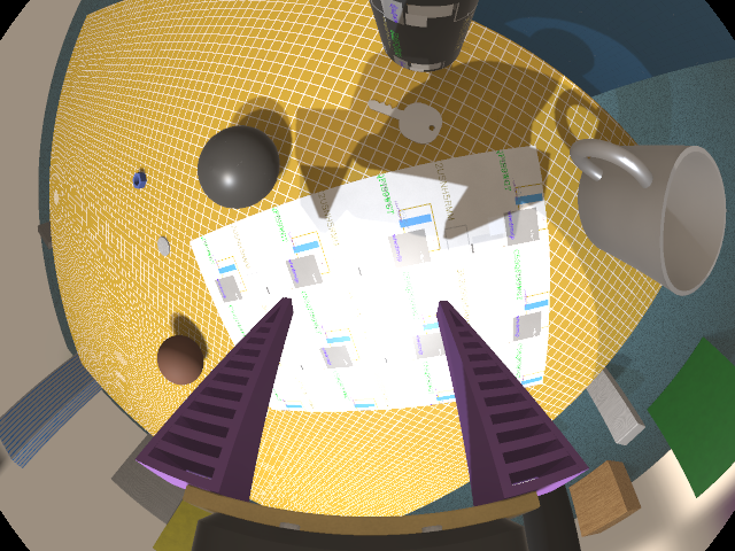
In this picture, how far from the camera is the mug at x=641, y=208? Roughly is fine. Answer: 3 in
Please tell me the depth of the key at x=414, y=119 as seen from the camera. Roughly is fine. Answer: 6 in
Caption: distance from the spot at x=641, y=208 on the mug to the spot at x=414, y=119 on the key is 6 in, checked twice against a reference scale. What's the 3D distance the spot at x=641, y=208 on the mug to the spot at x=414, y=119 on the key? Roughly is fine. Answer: 6 in
